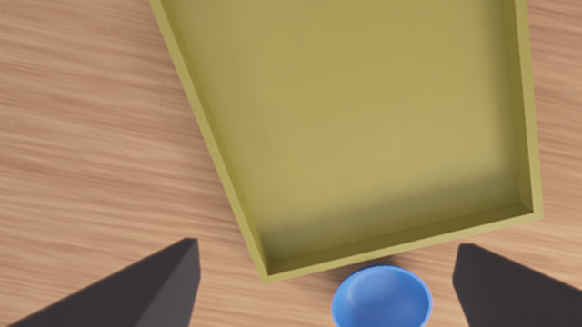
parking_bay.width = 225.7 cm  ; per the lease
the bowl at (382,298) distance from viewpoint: 39.4 cm.
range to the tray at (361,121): 32.8 cm.
